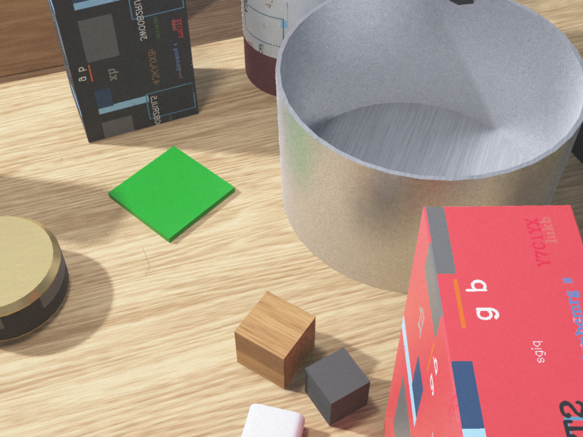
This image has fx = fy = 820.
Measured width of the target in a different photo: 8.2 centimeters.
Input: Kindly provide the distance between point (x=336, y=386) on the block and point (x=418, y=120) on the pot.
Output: 26.6 centimeters.
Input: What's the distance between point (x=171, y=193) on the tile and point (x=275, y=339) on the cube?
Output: 17 centimeters.
